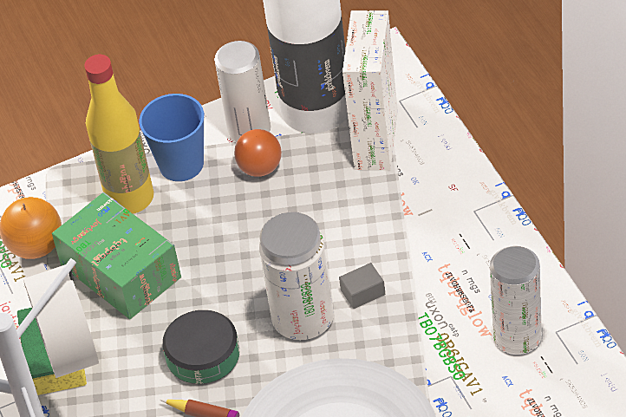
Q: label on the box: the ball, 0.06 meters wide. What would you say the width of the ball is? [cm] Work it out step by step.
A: True size = 6.0 cm, as given
No estimate is needed, so the answer is 6.0 cm.
